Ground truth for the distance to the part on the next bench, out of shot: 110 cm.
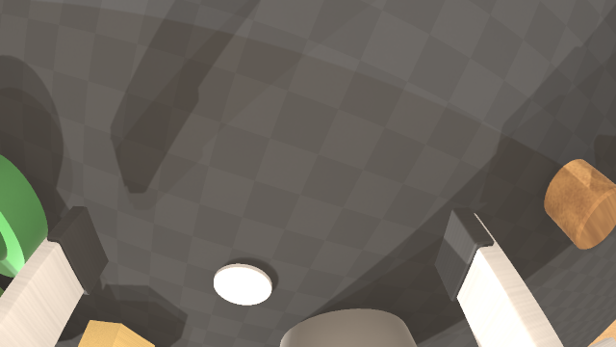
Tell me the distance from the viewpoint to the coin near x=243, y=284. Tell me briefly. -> It's about 11.3 cm away.
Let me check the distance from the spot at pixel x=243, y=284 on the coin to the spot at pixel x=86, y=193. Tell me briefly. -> 6.6 cm
